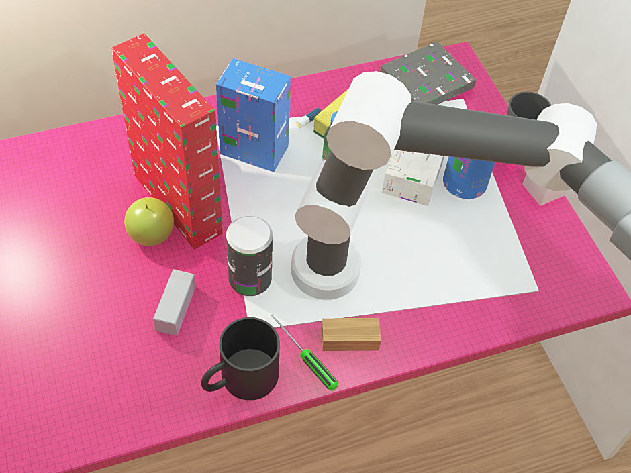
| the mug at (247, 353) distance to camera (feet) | 4.2 |
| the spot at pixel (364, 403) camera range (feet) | 6.8 |
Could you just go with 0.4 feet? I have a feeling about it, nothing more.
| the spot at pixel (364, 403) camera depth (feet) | 6.8 |
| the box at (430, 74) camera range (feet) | 5.3 |
